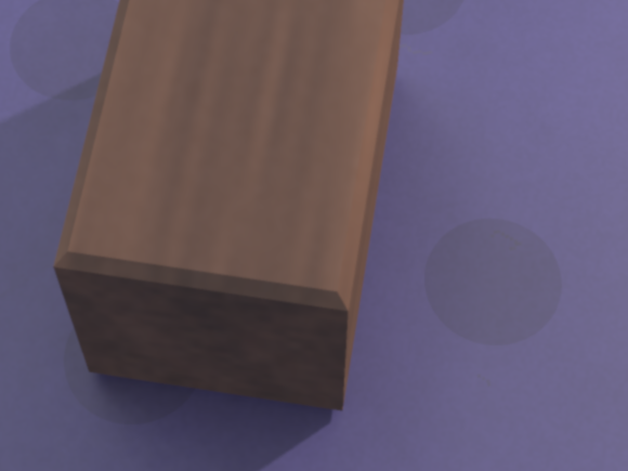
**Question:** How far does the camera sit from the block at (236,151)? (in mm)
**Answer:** 194mm.

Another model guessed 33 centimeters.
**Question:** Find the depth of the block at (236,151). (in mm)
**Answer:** 194mm.

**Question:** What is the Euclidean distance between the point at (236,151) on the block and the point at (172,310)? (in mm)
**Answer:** 20mm.

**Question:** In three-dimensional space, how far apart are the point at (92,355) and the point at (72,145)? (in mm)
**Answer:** 35mm.

